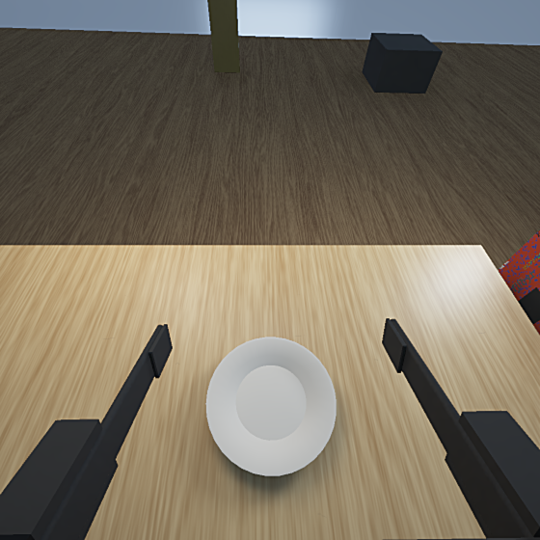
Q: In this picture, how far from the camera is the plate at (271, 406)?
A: Approximately 361 mm.
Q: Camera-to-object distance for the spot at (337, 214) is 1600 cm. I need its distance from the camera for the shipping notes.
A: About 1617 mm, going by the photo. Is 1600 cm a typo?
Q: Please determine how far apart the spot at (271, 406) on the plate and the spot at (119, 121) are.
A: Approximately 2513 mm.
